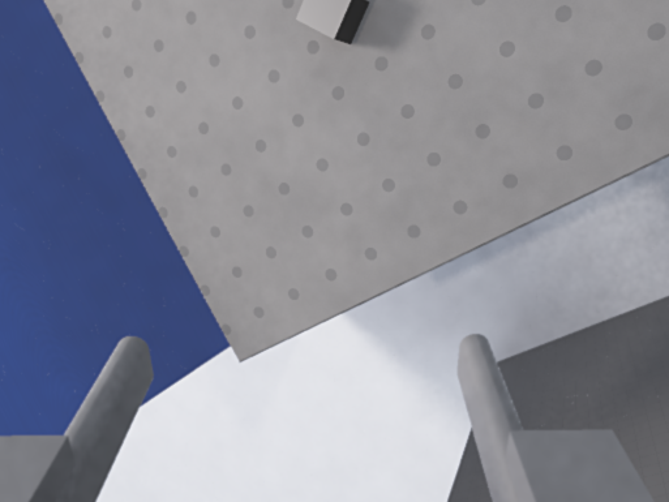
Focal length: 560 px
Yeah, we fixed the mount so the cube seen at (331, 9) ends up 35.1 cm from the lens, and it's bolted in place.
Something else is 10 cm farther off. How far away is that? 45.1 cm
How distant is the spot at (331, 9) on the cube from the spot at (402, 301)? 79.6 cm
